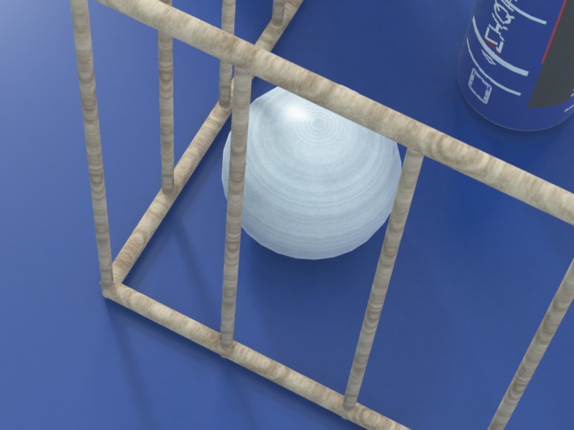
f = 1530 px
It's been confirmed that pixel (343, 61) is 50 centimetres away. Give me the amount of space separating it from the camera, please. 50 centimetres.
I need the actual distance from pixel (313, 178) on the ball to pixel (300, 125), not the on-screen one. Roughly 1.5 centimetres.
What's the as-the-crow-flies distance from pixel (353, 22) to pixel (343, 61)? Roughly 1.6 centimetres.
